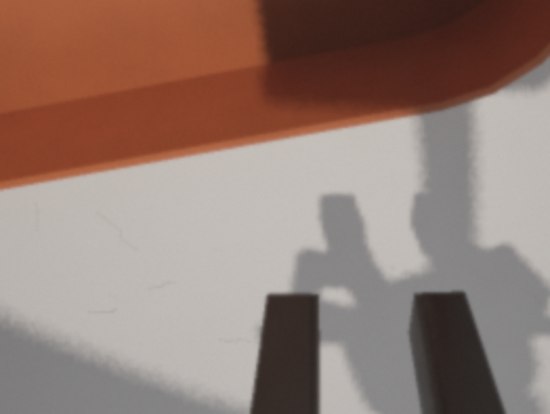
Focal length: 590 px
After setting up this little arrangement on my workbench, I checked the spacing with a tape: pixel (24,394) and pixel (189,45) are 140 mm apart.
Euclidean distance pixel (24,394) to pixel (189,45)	140 mm
